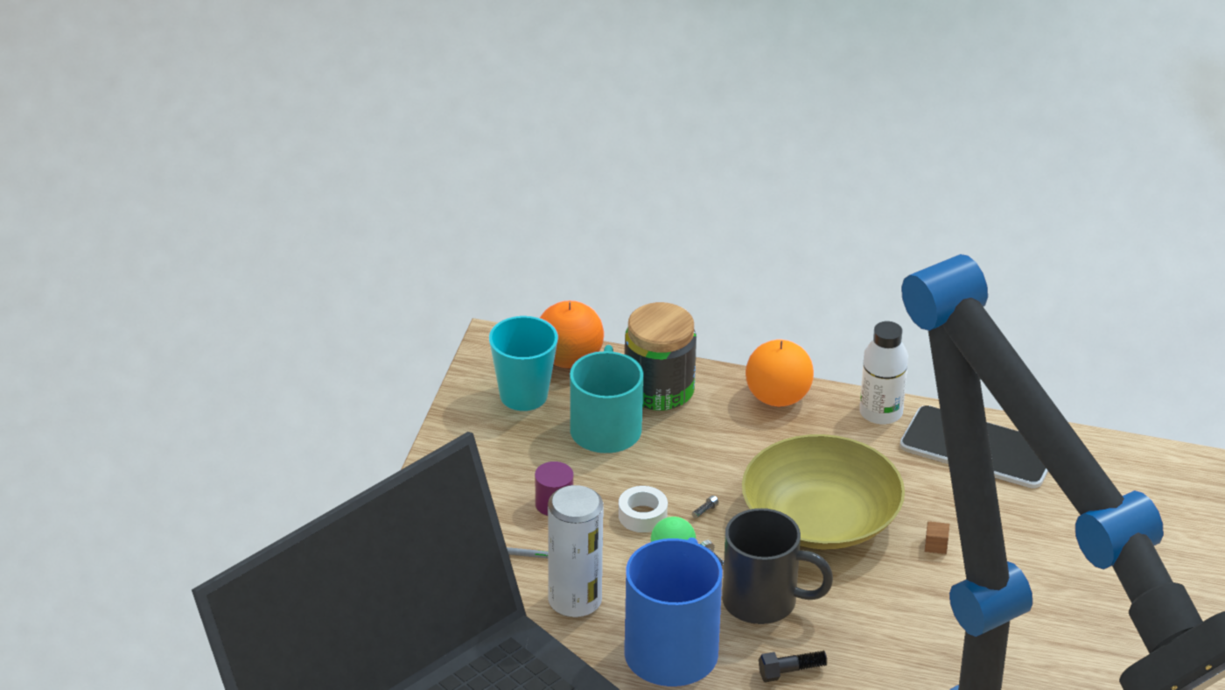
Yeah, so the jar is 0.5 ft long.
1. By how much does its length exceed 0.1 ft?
0.4 ft
